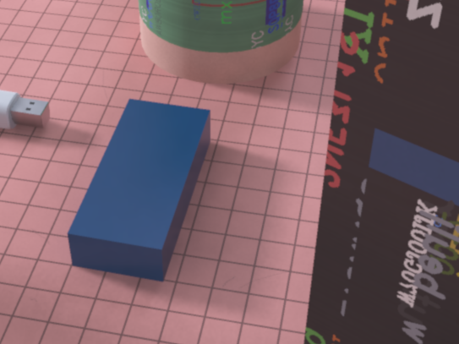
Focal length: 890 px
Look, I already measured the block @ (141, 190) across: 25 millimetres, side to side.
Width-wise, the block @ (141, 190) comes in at 25 millimetres.
